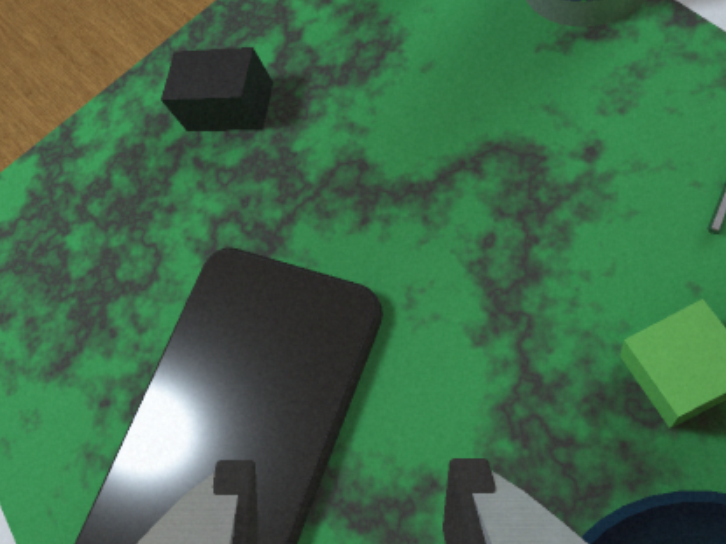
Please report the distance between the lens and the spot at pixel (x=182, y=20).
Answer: Close to 64.3 in.
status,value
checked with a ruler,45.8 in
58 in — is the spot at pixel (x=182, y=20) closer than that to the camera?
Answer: yes
